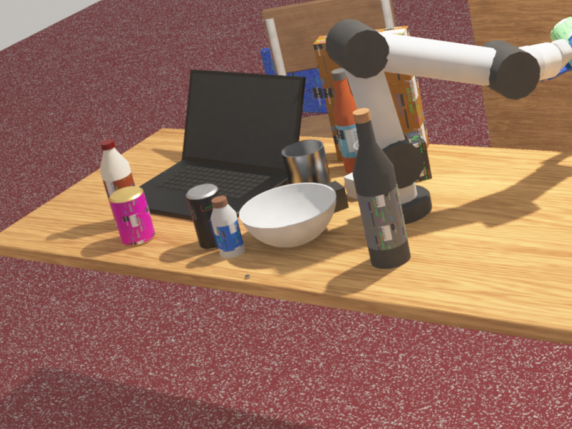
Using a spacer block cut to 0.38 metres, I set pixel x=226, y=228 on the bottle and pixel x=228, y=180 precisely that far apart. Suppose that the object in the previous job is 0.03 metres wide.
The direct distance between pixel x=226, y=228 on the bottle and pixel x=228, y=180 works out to 0.38 metres.
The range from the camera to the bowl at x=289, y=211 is 2.61 metres.
